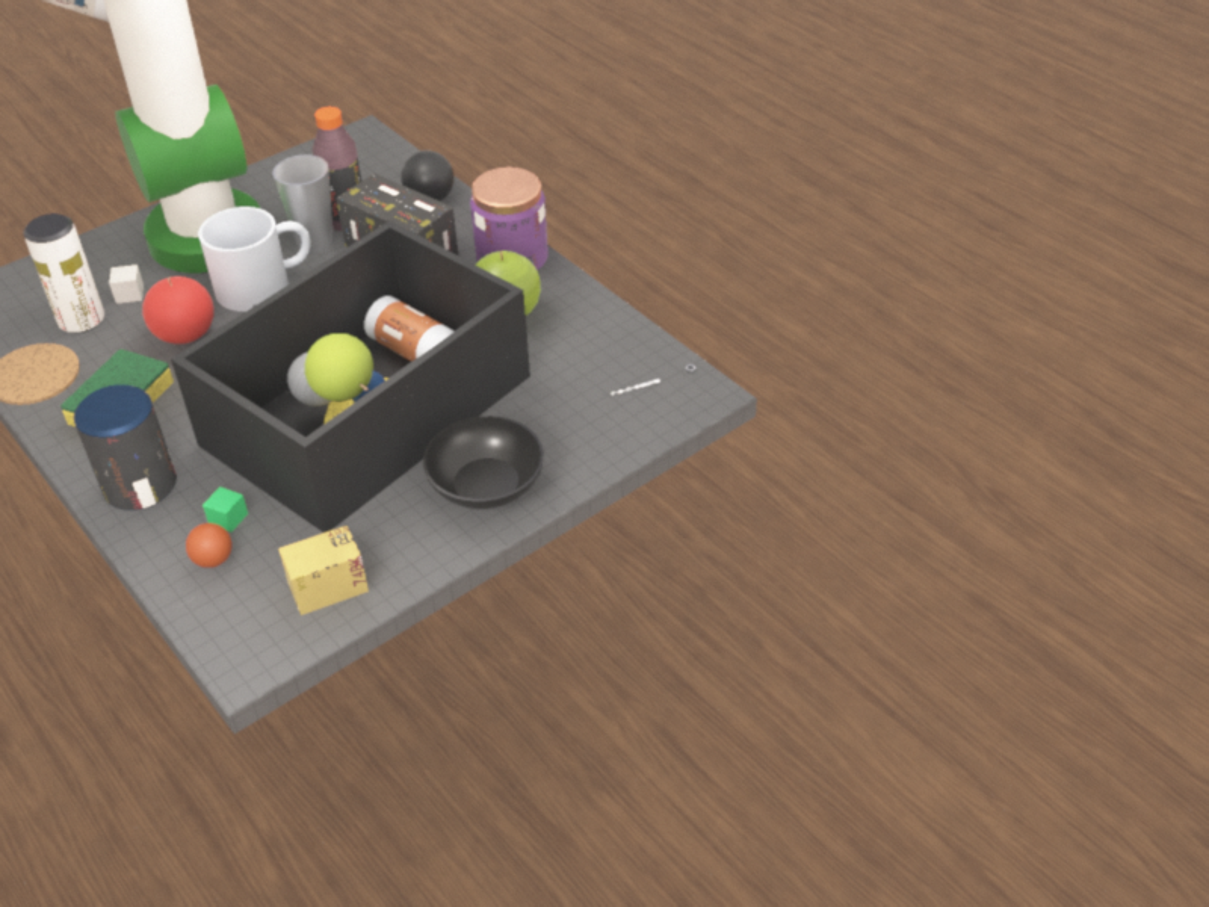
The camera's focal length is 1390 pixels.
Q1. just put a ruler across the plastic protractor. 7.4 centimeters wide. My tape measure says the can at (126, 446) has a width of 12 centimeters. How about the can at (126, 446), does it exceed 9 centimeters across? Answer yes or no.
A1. Yes

